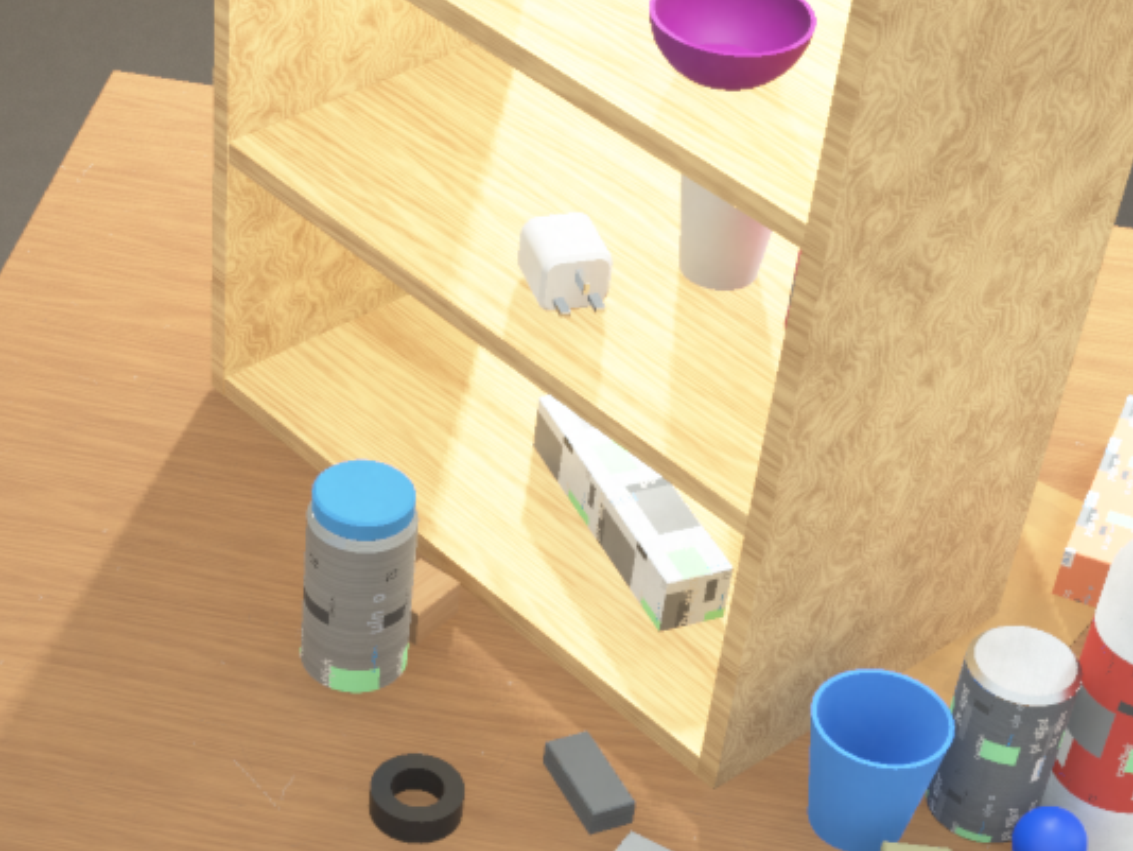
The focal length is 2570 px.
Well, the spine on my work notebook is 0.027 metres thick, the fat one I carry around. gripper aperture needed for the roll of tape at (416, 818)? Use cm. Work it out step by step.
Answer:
Depth ≈ 150.3 cm
Opposite edges: (370, 799), (463, 799)
Size in the image = 463 - 370 = 93 px
Actual size = depth × size in the image / focal length = 150.3 × 93 / 2570 = 5.4 cm
